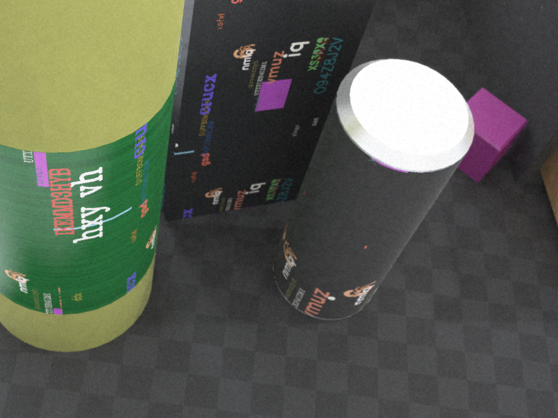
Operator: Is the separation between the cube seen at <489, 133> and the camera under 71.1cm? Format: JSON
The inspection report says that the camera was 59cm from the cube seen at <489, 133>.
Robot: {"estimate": true}
